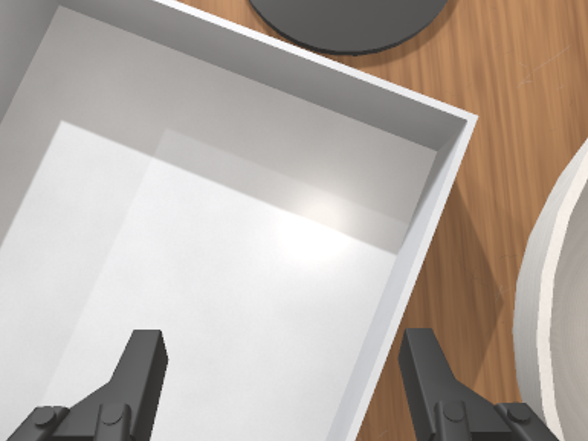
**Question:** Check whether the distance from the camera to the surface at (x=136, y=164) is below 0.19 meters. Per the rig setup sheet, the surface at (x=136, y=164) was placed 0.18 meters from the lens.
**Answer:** yes

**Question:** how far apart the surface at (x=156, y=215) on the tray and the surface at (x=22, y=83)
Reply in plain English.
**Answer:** The segment joining the surface at (x=156, y=215) on the tray and the surface at (x=22, y=83) has a length of 0.075 meters.

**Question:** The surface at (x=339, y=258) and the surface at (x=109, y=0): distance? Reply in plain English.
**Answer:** Straight-line distance, the surface at (x=339, y=258) to the surface at (x=109, y=0): 0.121 meters.

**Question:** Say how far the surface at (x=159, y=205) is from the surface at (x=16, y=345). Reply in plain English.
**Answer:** From the surface at (x=159, y=205) to the surface at (x=16, y=345) it is 0.072 meters.

